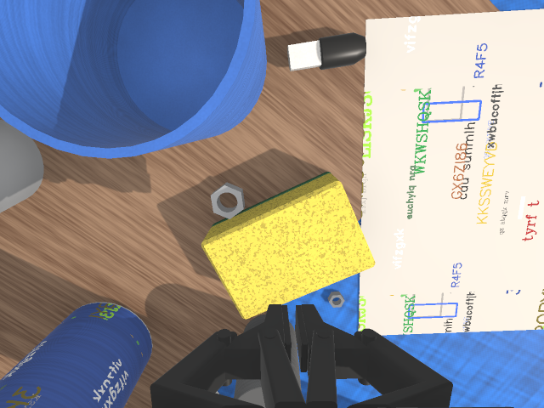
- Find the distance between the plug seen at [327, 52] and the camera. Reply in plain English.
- The plug seen at [327, 52] has a depth from the camera of 16.6 cm.
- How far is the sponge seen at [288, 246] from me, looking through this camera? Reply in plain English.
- In camera coordinates, the sponge seen at [288, 246] has a depth of 17.5 cm.
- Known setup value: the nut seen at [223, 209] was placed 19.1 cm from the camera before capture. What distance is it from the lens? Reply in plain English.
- Seen from the camera, the nut seen at [223, 209] lies at a depth of 19.1 cm.
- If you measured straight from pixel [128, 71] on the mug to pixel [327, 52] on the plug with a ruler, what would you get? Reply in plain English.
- Measured point to point, pixel [128, 71] on the mug and pixel [327, 52] on the plug are 10.9 cm apart.
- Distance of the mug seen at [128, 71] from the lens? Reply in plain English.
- The mug seen at [128, 71] has a depth from the camera of 17.3 cm.
